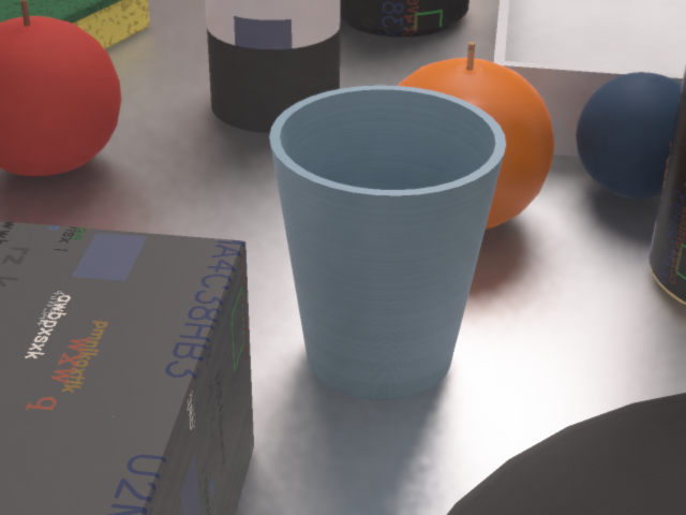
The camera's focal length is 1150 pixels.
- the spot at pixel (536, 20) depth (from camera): 0.619 m.
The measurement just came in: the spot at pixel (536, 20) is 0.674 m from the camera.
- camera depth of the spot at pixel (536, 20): 0.674 m.
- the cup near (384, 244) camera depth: 0.349 m.
